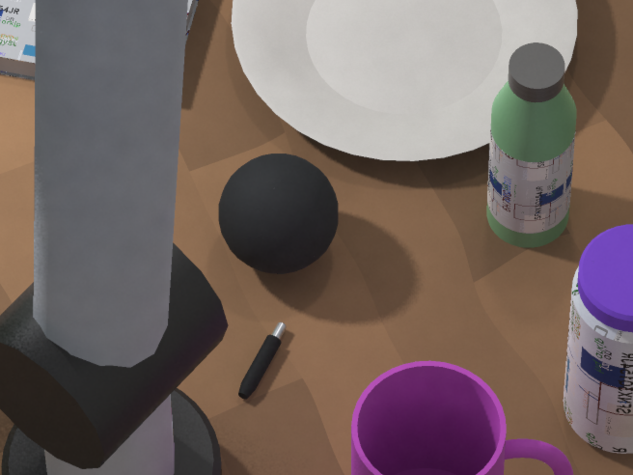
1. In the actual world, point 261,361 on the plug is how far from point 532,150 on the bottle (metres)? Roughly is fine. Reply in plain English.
Approximately 0.2 m.
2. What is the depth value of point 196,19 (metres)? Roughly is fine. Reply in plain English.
Around 2.6 m.
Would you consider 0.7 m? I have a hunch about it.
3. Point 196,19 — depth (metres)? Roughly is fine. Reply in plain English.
Around 2.6 m.
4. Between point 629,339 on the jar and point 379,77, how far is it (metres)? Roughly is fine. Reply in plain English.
They're about 0.3 m apart.
